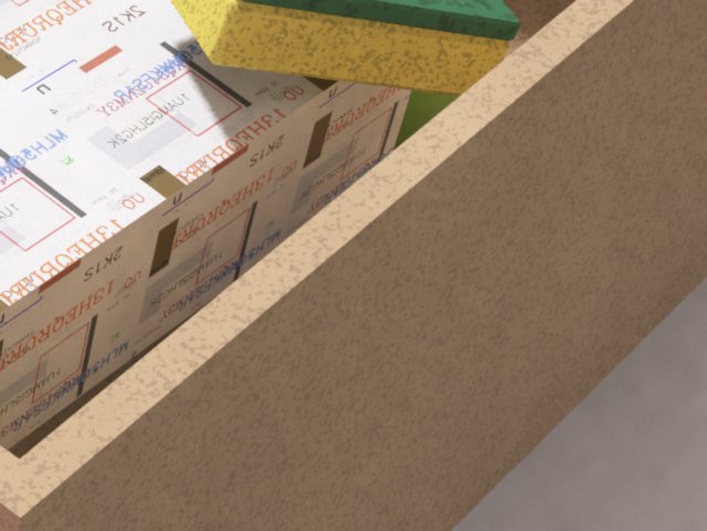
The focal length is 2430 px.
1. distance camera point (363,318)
56.7 cm.
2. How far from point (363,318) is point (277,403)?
3.1 cm.
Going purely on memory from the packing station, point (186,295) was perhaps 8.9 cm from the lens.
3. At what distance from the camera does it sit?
65.6 cm.
